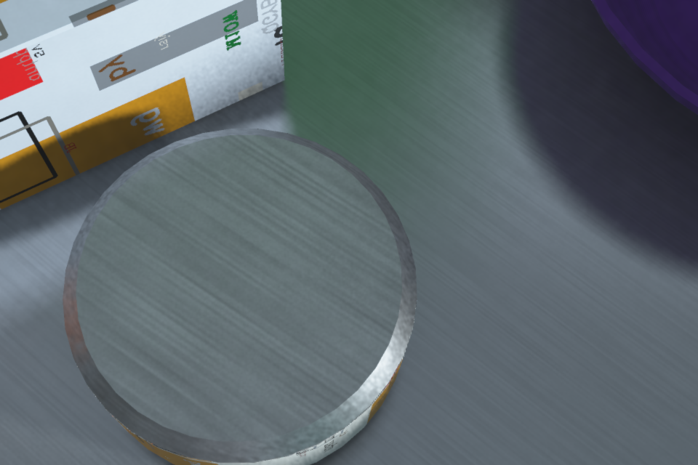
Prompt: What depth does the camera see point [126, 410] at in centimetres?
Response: 21.2

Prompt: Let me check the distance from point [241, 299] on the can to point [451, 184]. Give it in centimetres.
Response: 8.2

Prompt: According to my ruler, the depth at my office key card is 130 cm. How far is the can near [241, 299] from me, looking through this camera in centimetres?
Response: 22.2

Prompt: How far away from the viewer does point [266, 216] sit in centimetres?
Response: 23

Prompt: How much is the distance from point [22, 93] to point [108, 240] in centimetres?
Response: 4.1

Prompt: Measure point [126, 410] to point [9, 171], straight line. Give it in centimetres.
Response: 7.9

